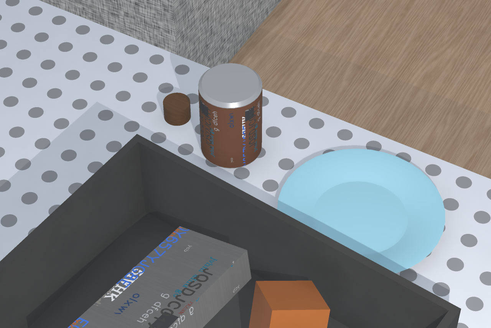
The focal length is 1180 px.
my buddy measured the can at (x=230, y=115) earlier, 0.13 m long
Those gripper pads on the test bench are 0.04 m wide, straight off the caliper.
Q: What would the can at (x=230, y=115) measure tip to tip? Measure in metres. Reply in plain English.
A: The overall length of the can at (x=230, y=115) works out to 0.13 m.
